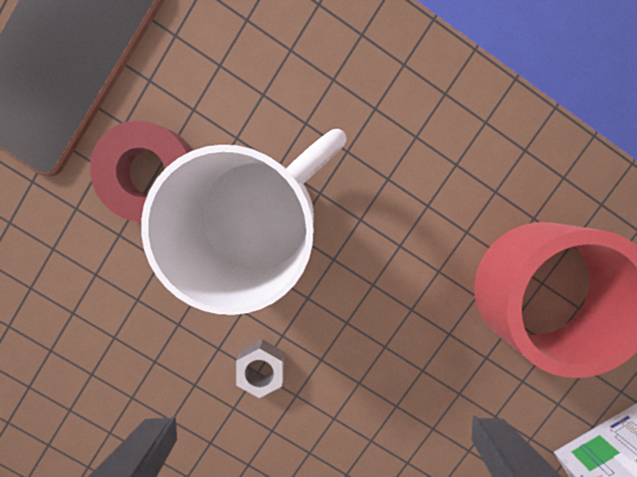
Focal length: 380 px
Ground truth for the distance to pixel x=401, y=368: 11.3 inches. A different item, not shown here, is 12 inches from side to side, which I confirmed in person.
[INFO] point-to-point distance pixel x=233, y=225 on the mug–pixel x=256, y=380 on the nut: 4.5 inches
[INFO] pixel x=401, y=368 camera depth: 11.3 inches
